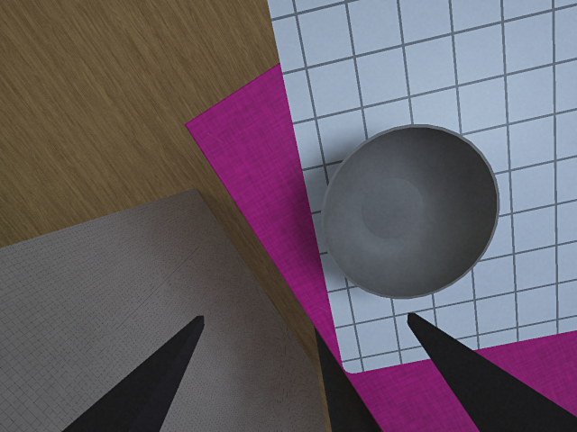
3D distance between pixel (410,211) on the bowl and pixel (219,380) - 642 mm
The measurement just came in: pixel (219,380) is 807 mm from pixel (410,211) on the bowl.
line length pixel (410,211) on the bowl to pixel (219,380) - 807 mm
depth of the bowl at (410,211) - 416 mm
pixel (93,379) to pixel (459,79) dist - 821 mm
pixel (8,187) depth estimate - 1557 mm
